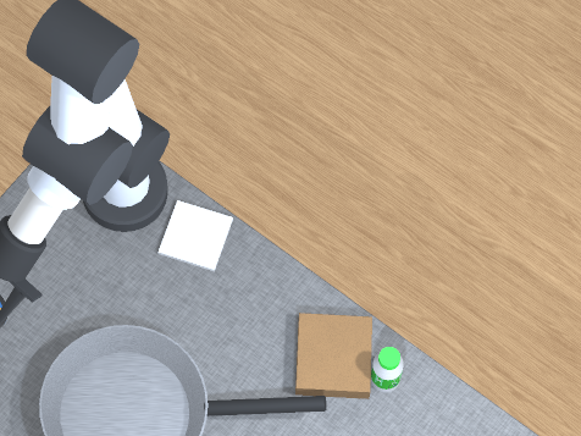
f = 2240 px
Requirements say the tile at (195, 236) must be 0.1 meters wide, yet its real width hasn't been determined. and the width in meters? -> 0.09 meters.
